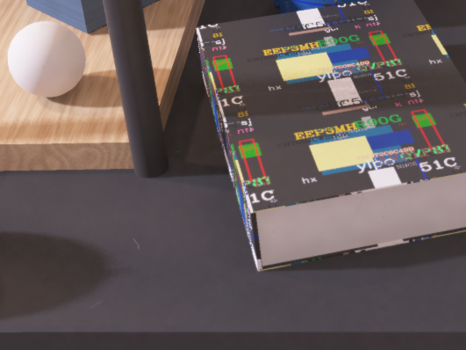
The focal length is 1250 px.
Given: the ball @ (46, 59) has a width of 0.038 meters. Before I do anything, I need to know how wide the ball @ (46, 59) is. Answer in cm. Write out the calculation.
Actual span = 3.8 cm (given)
No estimate is needed, so the answer is 3.8 cm.
